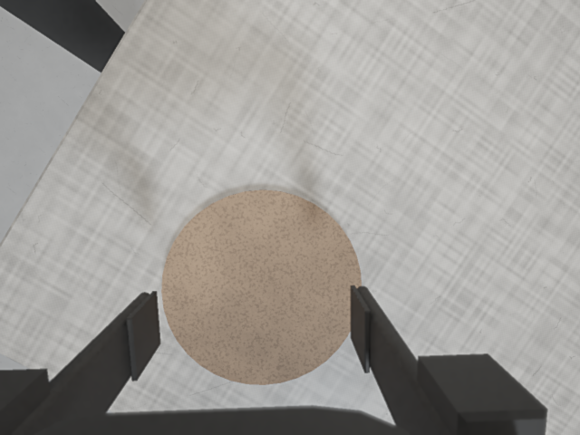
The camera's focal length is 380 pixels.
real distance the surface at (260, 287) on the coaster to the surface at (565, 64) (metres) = 0.191
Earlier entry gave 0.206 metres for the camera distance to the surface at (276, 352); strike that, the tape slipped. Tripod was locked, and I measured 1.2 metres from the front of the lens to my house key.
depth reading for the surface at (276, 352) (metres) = 0.192
